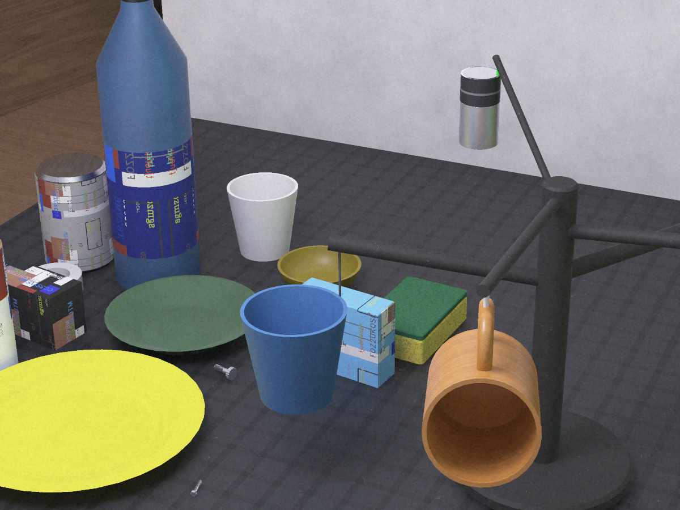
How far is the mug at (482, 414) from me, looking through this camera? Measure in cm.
93.5 cm

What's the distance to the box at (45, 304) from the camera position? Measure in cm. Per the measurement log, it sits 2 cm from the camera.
That 2 cm doesn't fit this picture. I'd estimate 127.2 cm.

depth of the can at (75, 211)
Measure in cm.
139.5 cm

